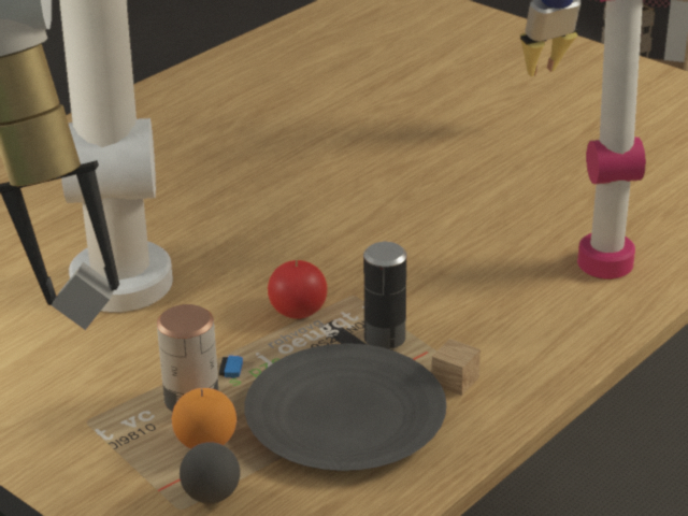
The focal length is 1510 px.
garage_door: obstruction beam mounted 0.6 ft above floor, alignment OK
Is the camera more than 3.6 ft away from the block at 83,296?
yes
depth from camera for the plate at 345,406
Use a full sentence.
Seen from the camera, the plate at 345,406 lies at a depth of 5.9 ft.
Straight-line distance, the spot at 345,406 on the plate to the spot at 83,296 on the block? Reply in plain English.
Straight-line distance, the spot at 345,406 on the plate to the spot at 83,296 on the block: 1.4 ft.
